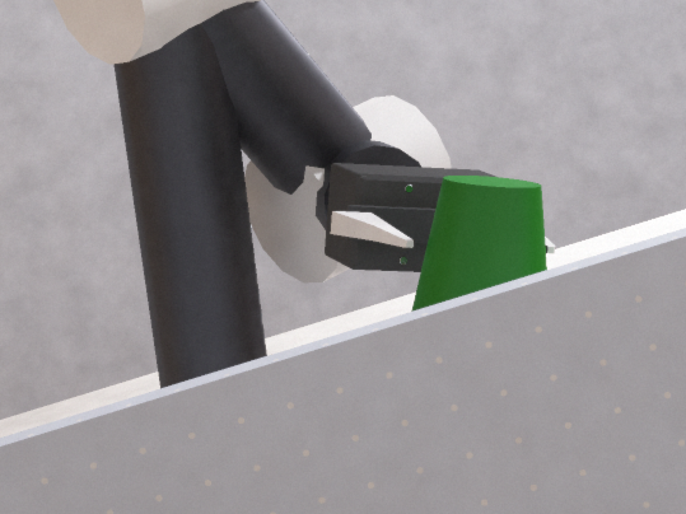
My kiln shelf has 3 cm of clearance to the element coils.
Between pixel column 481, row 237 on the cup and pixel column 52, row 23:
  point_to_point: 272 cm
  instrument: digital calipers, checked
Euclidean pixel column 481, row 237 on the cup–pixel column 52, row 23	272 cm.
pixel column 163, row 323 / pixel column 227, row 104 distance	13 cm.
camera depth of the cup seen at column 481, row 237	146 cm.
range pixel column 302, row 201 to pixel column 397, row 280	258 cm.
